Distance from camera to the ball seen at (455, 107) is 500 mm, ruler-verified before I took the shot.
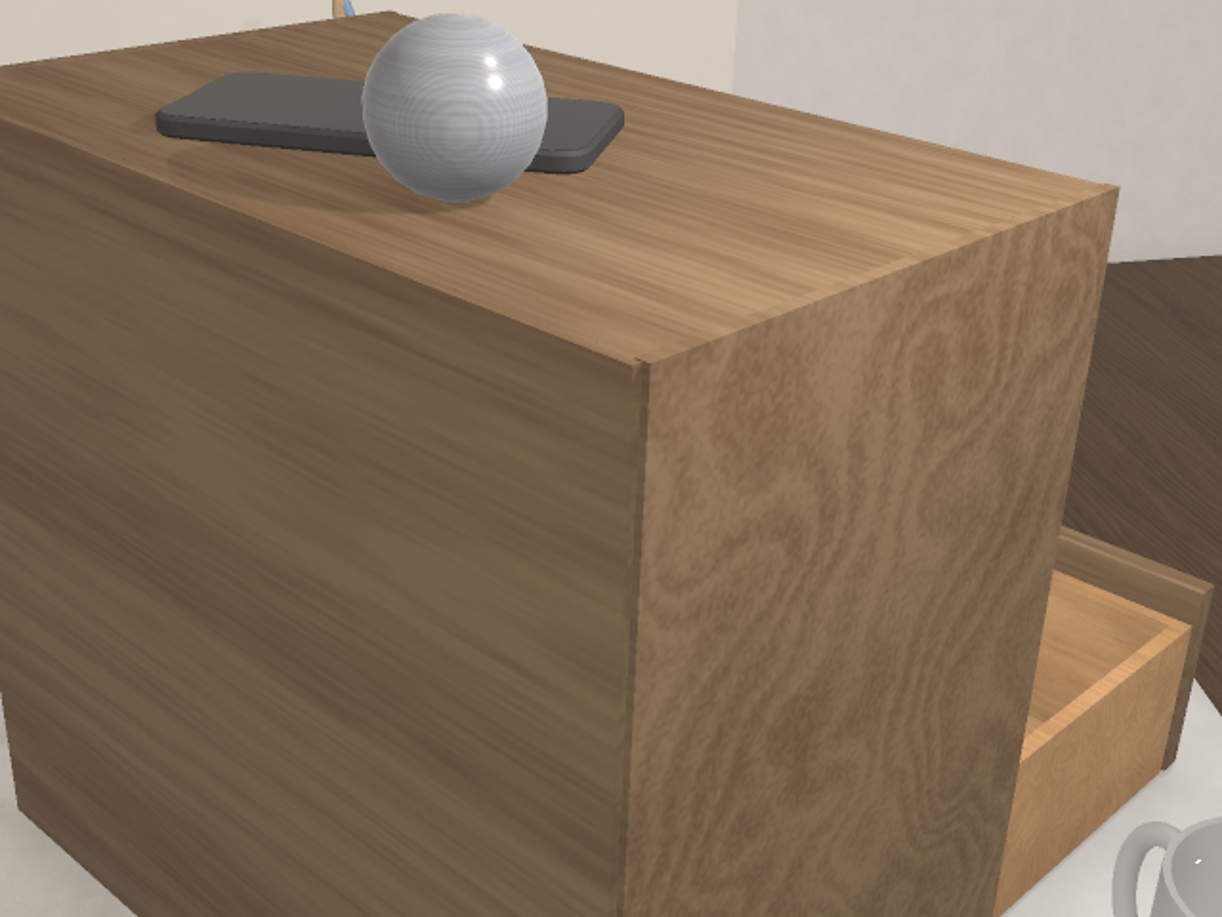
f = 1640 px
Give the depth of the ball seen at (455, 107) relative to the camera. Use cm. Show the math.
Depth ≈ 50.0 cm (your figure)
So the depth is 50.0 cm.
